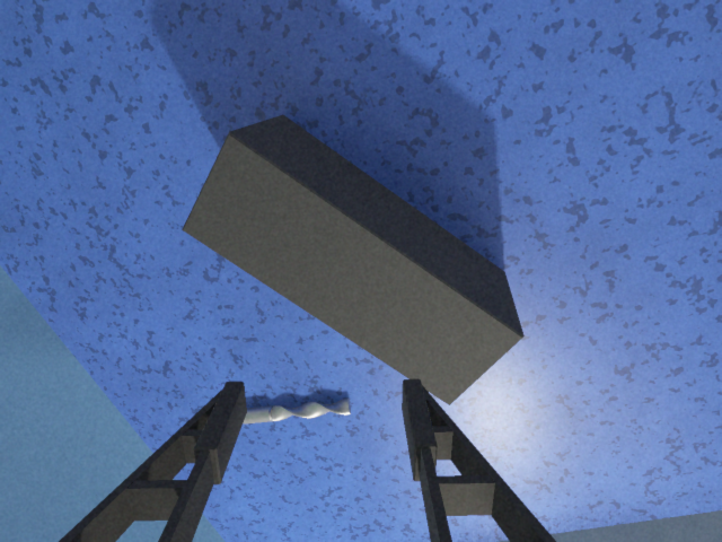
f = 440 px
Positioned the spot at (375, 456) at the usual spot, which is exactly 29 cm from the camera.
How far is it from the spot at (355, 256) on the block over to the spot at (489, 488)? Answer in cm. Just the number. 10
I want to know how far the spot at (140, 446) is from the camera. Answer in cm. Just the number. 120
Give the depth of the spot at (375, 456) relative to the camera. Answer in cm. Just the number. 29
